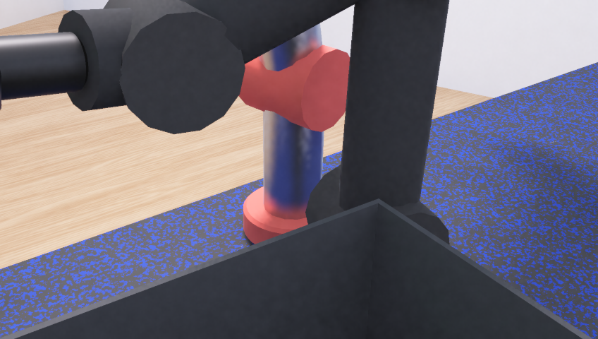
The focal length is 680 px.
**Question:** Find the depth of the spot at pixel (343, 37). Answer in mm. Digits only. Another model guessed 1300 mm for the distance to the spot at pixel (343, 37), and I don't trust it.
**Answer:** 3236

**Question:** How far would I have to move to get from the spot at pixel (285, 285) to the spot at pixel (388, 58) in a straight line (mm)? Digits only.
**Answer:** 176

